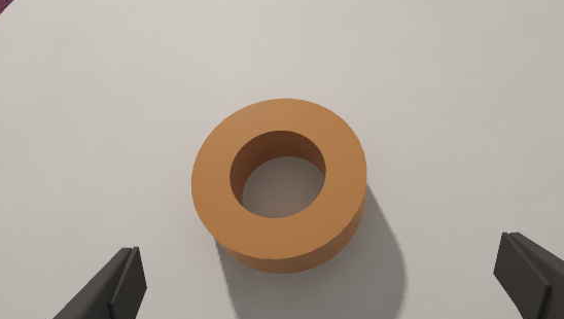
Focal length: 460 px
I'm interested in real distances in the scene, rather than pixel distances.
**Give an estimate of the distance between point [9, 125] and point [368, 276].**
16.3 centimetres

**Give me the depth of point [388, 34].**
19.4 centimetres

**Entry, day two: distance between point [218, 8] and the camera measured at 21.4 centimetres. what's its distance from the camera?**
21.4 centimetres

